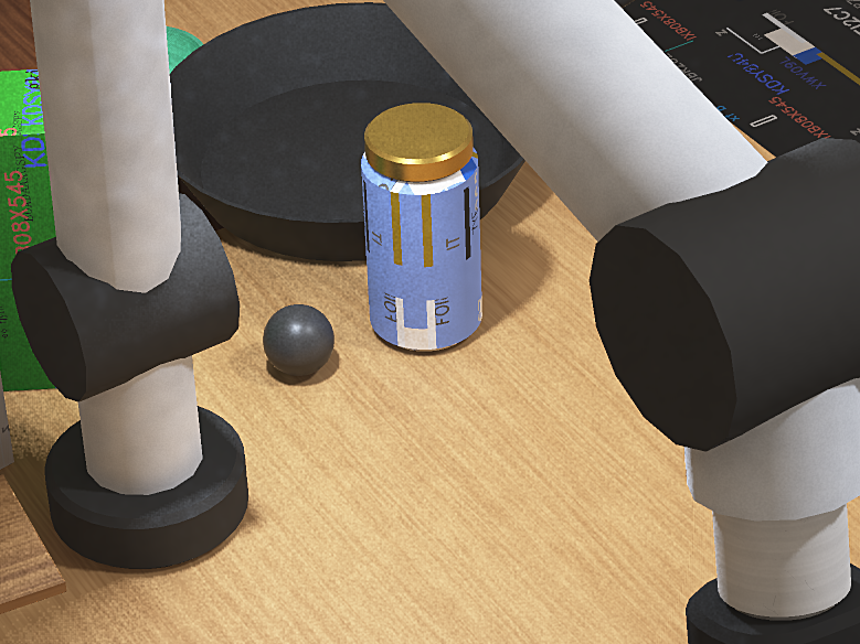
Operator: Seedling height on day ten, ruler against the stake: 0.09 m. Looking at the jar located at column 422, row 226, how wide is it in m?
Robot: 0.06
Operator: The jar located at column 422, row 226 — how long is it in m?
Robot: 0.14
